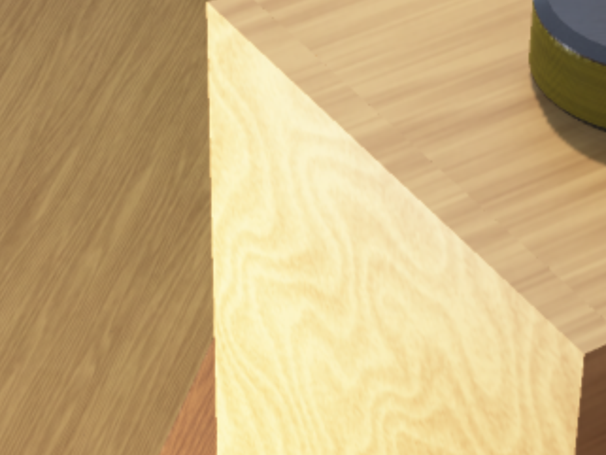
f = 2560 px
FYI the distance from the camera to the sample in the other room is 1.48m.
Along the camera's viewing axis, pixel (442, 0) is 0.94m out.
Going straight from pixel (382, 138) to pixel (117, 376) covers 1.91m.
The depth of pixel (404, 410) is 0.91m.
